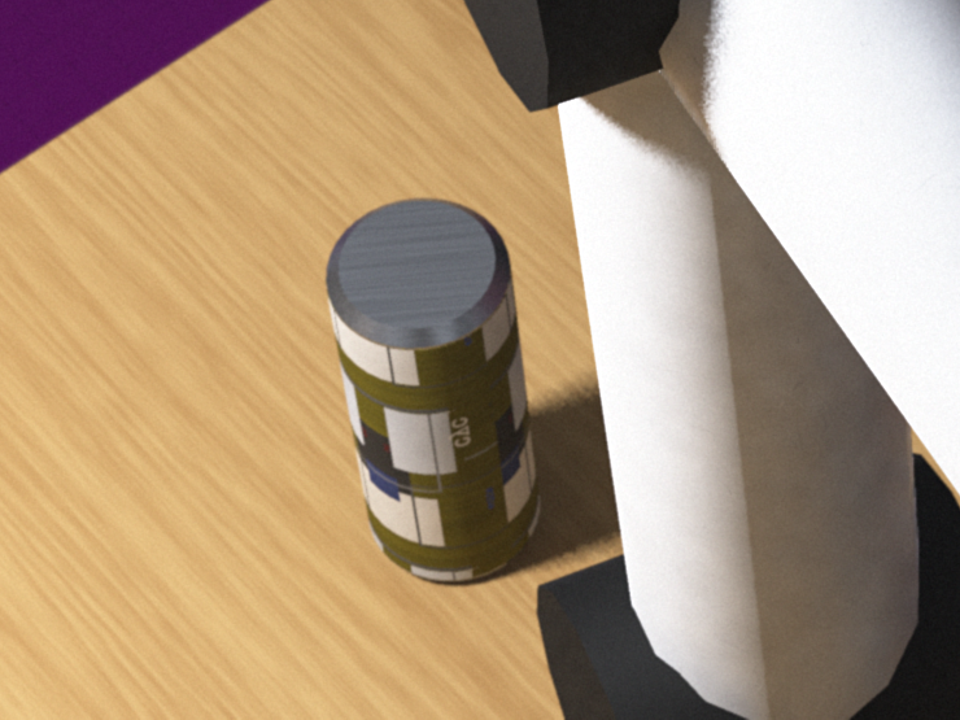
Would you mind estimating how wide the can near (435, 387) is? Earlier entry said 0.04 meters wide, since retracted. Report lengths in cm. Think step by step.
Distance ≈ 131.1 cm
Edge pixels: (348, 404), (523, 375)
Size in pixels = √((523 - 348)² + (404 - 375)²) = 177 px
Focal length ≈ 4490 px
True size = distance × size in pixels / focal length = 131.1 × 177 / 4490 = 5.2 cm
